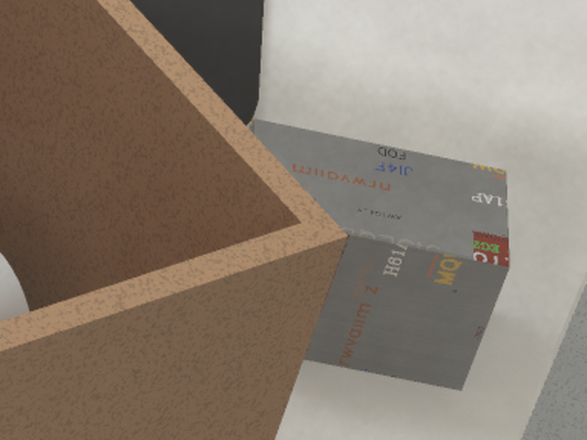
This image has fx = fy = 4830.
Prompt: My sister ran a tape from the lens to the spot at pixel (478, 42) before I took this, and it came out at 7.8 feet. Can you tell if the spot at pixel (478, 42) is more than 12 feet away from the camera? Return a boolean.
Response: False

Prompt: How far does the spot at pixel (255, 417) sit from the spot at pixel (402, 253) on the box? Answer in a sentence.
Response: Measured in 3D, the distance from the spot at pixel (402, 253) on the box to the spot at pixel (255, 417) is 0.6 feet.

